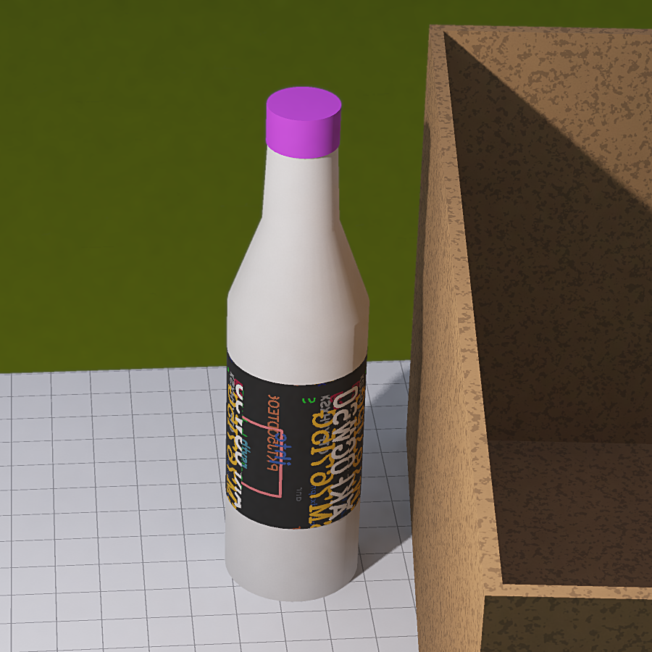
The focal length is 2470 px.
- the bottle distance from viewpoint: 102.7 cm.
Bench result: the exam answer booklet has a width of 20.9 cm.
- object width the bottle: 5.9 cm.
